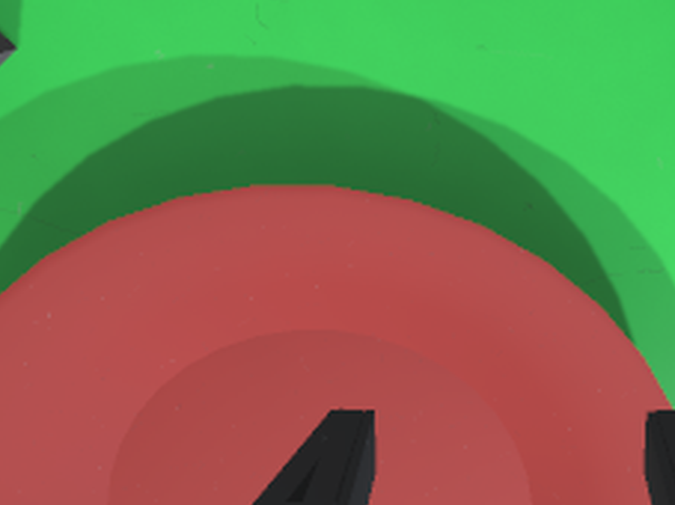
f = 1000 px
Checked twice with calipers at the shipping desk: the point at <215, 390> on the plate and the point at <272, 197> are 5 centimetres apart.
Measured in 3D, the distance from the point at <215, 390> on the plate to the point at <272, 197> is 5 centimetres.
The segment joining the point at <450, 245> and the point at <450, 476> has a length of 5.7 centimetres.
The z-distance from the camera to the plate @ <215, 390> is 21.4 centimetres.
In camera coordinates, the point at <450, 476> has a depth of 21.4 centimetres.
